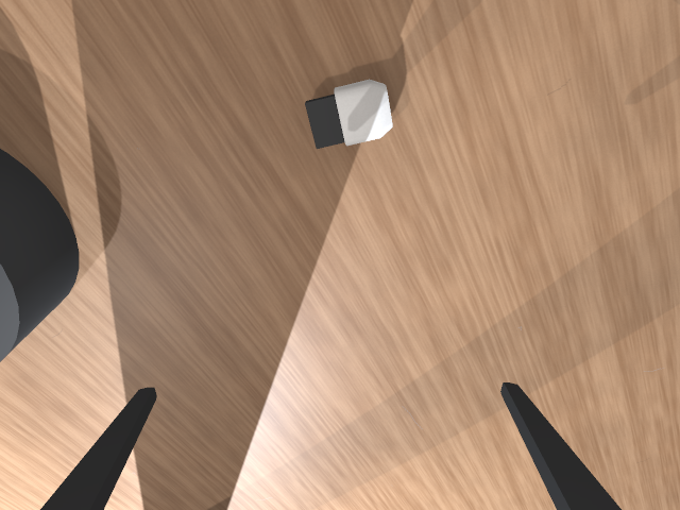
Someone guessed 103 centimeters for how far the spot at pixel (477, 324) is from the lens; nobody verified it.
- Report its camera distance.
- Maybe 24.5 centimeters.
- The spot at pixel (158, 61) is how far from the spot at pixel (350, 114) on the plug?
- It's about 8.6 centimeters.
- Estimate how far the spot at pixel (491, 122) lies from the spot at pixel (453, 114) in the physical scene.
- About 1.9 centimeters, straight-line.
